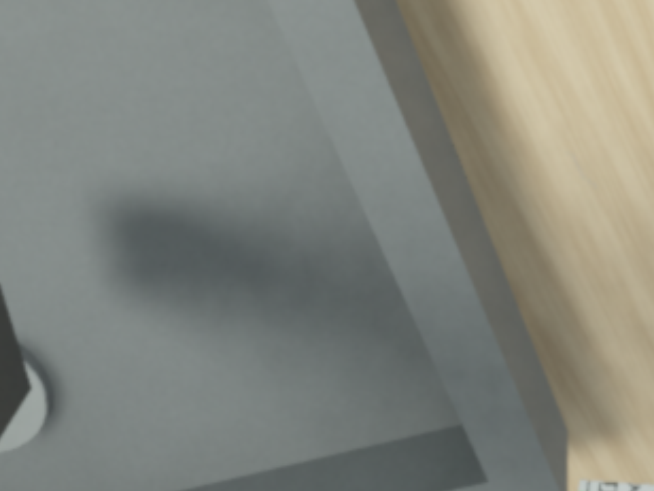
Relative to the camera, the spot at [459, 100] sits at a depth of 11 cm.
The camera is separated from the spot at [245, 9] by 11 cm.
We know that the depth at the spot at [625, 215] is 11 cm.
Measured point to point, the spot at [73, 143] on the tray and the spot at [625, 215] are 6 cm apart.
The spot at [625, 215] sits 11 cm from the camera.
